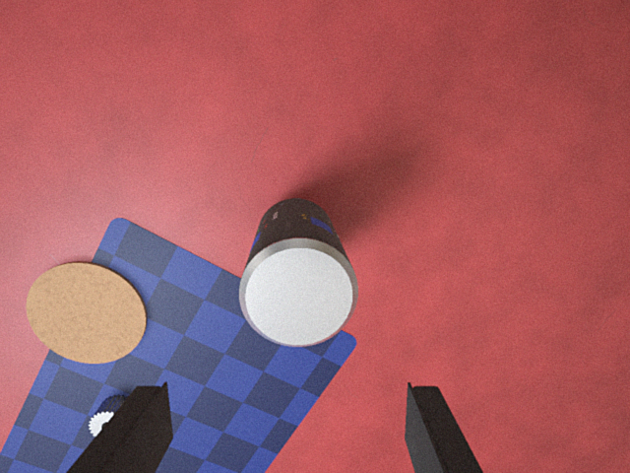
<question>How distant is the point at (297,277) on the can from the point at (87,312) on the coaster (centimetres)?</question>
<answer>23.3 centimeters</answer>
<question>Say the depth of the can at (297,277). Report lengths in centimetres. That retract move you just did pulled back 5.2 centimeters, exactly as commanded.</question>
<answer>18.3 centimeters</answer>
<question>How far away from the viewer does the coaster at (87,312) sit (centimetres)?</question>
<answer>30.6 centimeters</answer>
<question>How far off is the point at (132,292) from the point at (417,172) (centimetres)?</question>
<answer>26.9 centimeters</answer>
